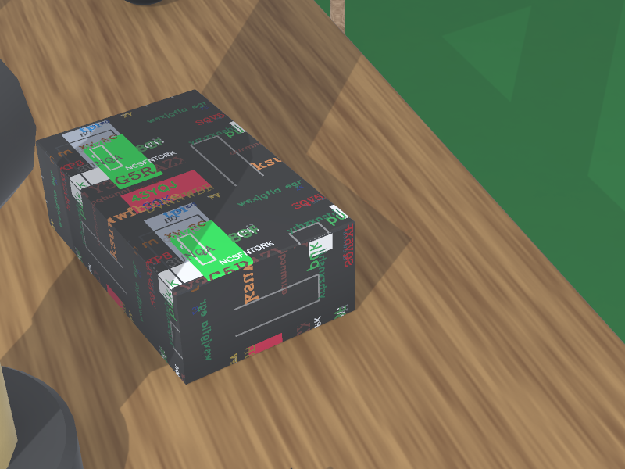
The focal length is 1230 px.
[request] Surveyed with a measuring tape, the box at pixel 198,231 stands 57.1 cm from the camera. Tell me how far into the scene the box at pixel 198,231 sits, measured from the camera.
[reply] Depth: 57.1 cm.
